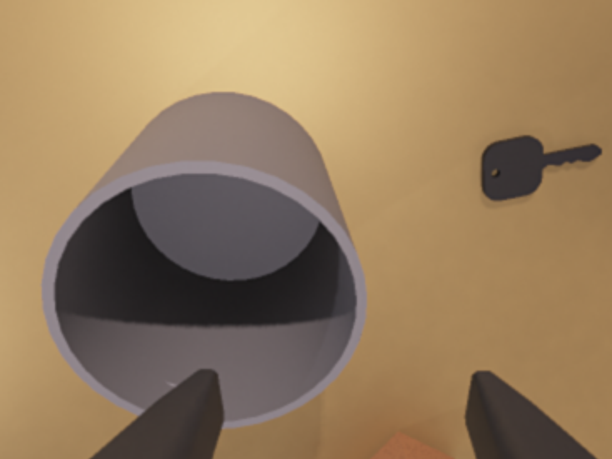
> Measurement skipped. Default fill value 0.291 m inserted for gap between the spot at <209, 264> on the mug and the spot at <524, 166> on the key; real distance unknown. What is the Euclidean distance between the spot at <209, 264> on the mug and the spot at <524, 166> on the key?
0.151 m.
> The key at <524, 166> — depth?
0.229 m.
